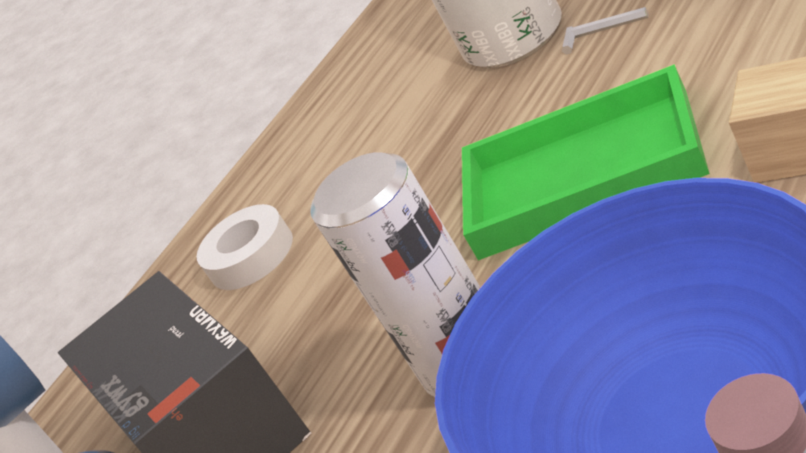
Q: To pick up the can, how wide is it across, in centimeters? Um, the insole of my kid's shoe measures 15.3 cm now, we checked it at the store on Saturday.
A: 5.2
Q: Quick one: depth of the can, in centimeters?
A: 65.4
